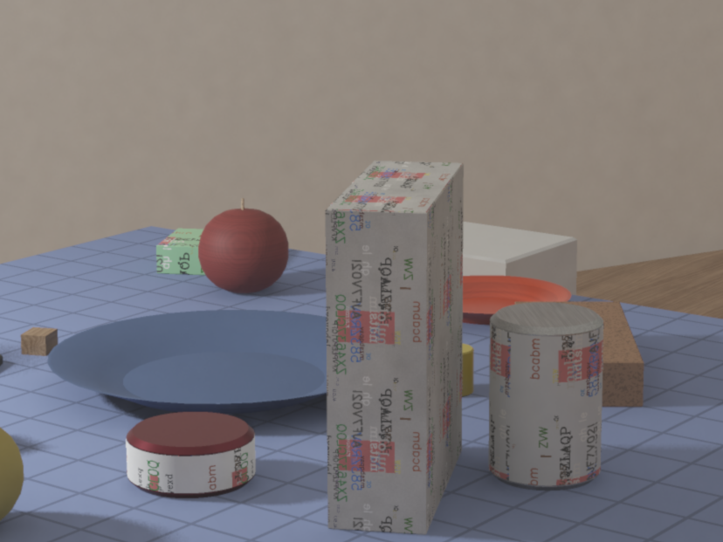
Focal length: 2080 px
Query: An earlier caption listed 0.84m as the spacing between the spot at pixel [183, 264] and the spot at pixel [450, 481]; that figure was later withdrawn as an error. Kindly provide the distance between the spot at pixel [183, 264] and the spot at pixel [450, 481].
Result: 0.64m
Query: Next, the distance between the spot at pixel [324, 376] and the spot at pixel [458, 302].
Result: 0.24m
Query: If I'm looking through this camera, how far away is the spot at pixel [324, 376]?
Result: 1.61m
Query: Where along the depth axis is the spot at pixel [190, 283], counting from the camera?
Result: 1.93m
